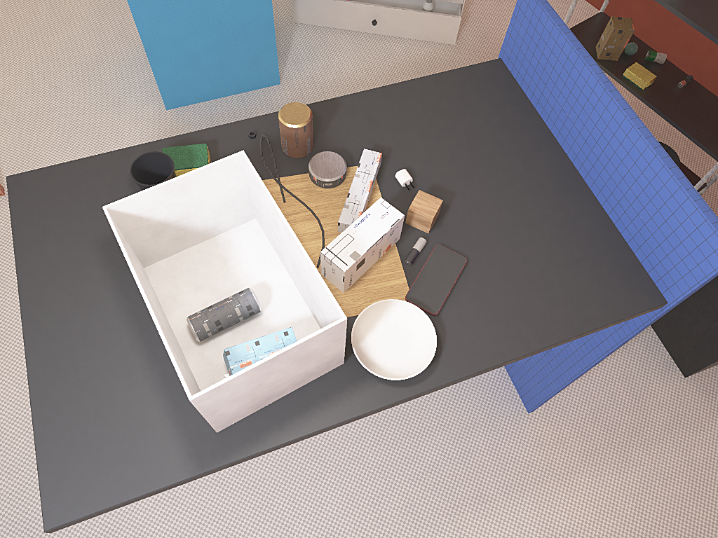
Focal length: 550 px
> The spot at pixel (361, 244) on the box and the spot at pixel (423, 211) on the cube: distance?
~176mm
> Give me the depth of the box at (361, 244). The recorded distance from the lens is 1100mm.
From what you told me, 1100mm.
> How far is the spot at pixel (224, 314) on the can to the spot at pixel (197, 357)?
Straight line: 100mm.
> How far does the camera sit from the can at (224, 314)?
The camera is 1061mm from the can at (224, 314).
